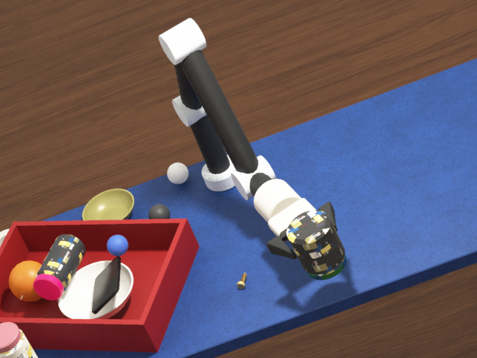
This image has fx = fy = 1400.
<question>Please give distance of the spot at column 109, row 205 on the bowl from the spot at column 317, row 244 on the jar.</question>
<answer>~0.62m</answer>
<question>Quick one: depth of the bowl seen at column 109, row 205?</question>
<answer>~2.81m</answer>
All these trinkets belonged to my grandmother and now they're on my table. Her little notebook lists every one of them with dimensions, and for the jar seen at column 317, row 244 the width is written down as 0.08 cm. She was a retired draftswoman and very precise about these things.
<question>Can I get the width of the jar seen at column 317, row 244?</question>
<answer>That 0.08 cm doesn't fit this picture. I'd estimate 0.08m.</answer>
